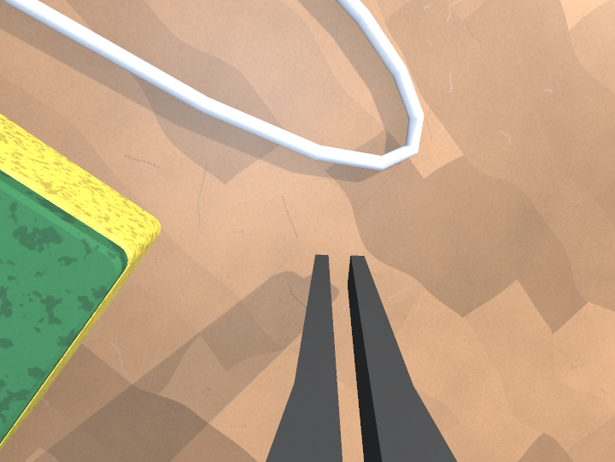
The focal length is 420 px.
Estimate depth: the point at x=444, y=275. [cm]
about 12.8 centimeters
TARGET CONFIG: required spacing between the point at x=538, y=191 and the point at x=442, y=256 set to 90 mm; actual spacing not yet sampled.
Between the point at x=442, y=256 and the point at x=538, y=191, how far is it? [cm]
about 3.4 centimeters
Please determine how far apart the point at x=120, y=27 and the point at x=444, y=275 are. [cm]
about 11.1 centimeters
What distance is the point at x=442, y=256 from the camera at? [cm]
about 12.6 centimeters
